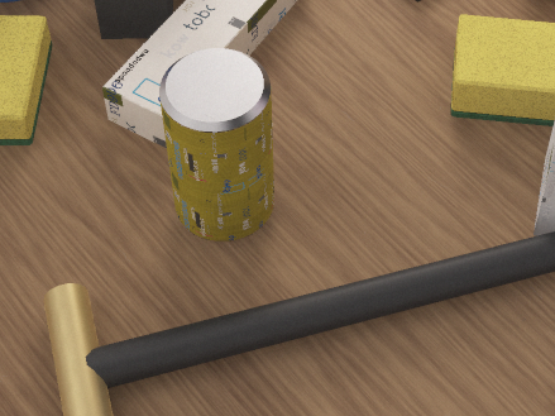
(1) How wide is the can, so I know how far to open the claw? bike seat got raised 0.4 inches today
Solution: Edge to edge, the can spans 2.5 inches.
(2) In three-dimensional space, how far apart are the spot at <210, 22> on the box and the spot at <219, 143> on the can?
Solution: The distance from the spot at <210, 22> on the box to the spot at <219, 143> on the can is 7.2 inches.
